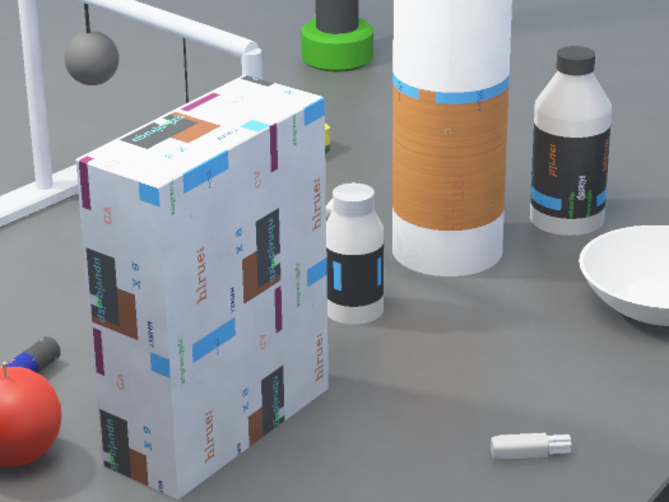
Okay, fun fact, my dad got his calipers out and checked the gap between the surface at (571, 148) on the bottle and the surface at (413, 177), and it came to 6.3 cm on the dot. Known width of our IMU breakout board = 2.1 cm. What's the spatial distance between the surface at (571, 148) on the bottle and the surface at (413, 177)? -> 6.3 cm
